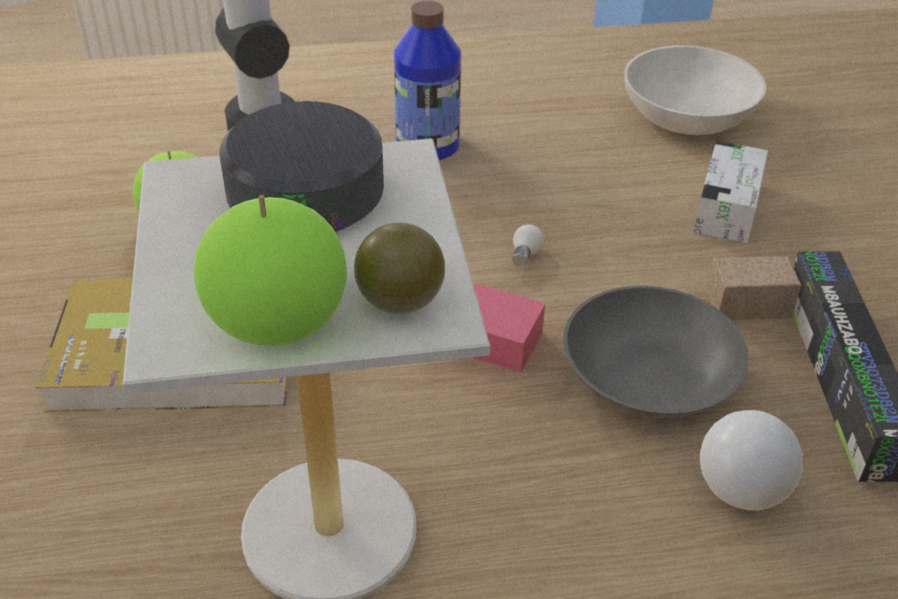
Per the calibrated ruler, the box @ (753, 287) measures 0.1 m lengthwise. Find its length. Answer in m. 0.1 m
